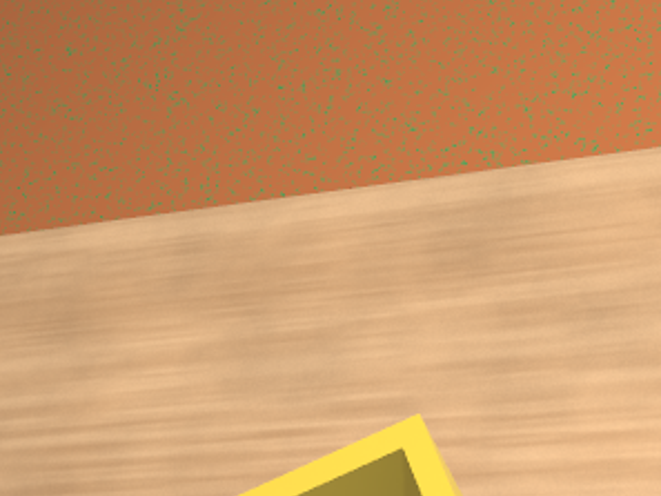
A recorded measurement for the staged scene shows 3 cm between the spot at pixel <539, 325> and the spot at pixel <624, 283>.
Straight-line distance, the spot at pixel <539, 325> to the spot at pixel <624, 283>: 3 cm.
